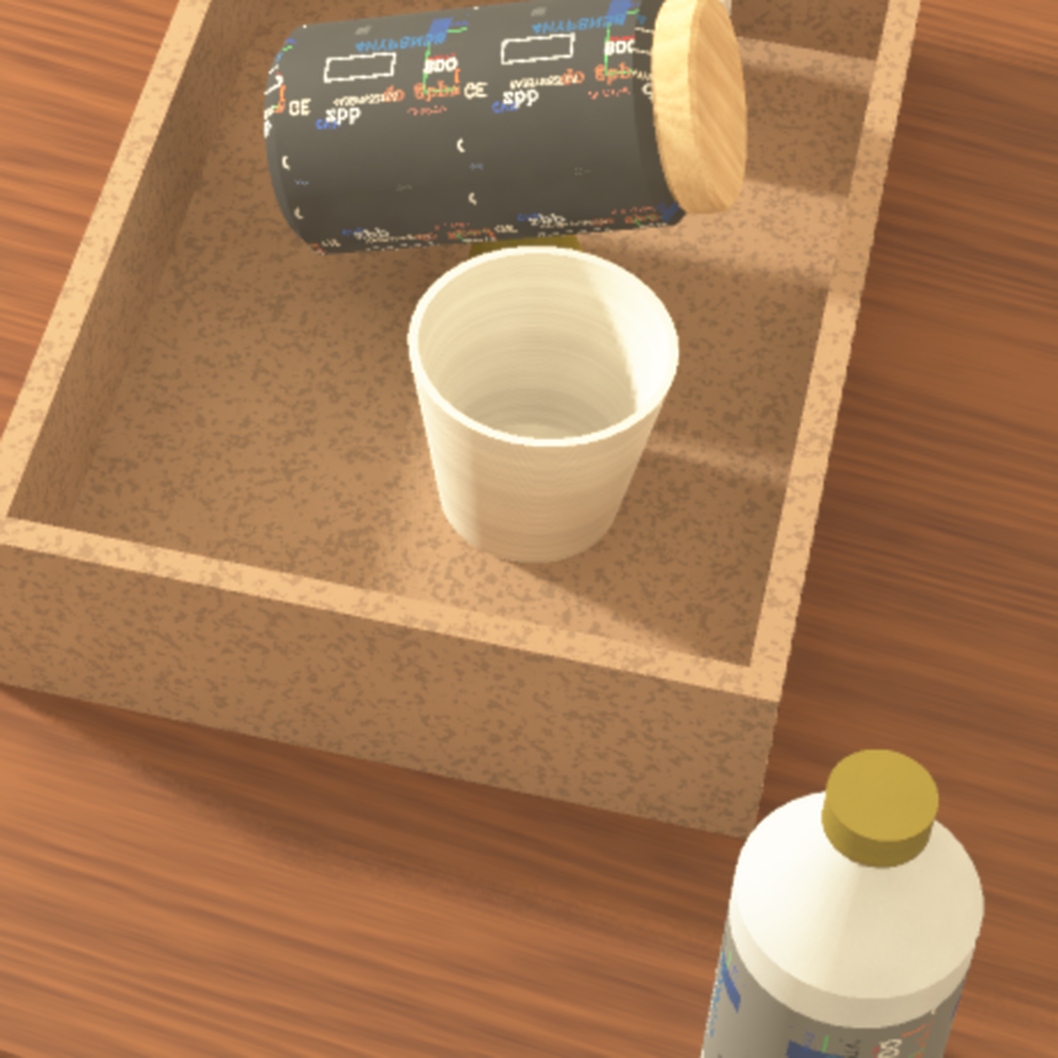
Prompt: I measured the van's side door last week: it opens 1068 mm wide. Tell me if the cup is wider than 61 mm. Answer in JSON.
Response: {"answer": true}

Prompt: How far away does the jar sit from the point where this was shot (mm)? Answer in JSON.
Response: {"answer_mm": 1149}

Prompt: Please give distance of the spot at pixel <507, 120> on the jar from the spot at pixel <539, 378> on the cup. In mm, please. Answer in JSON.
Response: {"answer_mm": 96}

